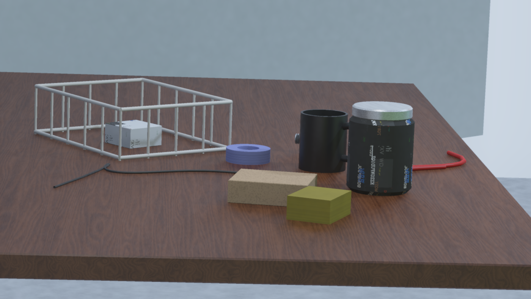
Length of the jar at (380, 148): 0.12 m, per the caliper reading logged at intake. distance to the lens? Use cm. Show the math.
True span = 12.0 cm (as stated)
Opposite edges: (378, 195), (382, 101)
Apparent span = √((382 − 378)² + (195 − 101)²) = 94 px
Focal length ≈ 1990 px
Depth = focal length × true span ÷ apparent span = 1990 × 12.0 ÷ 94 = 254.0 cm
